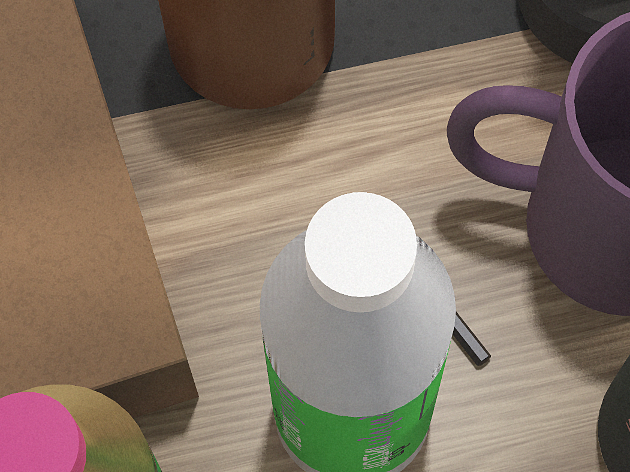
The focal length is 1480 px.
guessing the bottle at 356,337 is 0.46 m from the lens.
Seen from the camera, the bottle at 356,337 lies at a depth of 0.416 m.
